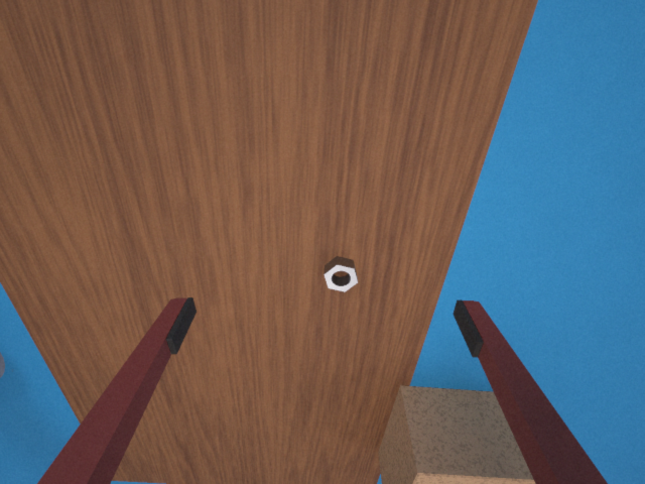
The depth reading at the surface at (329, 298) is 19.4 cm.
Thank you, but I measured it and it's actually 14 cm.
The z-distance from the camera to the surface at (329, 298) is 14 cm.
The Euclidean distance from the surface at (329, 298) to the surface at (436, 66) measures 9.2 cm.
